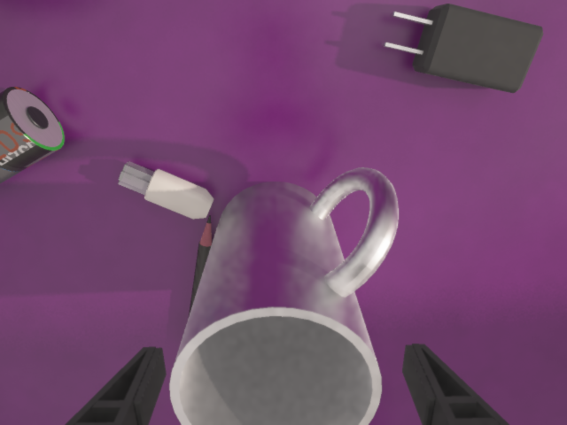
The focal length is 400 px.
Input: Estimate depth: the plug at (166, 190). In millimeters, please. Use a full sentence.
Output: Along the camera's viewing axis, the plug at (166, 190) is 207 millimeters out.
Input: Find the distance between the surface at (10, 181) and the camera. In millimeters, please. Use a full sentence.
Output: The surface at (10, 181) has a depth from the camera of 218 millimeters.
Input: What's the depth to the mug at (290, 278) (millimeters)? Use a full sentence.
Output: The z-distance from the camera to the mug at (290, 278) is 130 millimeters.
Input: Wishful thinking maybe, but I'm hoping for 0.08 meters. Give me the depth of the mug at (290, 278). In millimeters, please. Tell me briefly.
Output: The mug at (290, 278) is at a depth of 130 millimeters.
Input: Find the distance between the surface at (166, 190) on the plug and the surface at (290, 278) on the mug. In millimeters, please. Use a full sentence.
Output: The Euclidean distance from the surface at (166, 190) on the plug to the surface at (290, 278) on the mug measures 104 millimeters.
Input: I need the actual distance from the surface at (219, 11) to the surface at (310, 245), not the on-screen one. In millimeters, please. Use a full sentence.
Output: In the real scene, the surface at (219, 11) and the surface at (310, 245) are separated by 118 millimeters, point to point.
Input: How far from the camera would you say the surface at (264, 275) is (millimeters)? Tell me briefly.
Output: The surface at (264, 275) is at a depth of 131 millimeters.
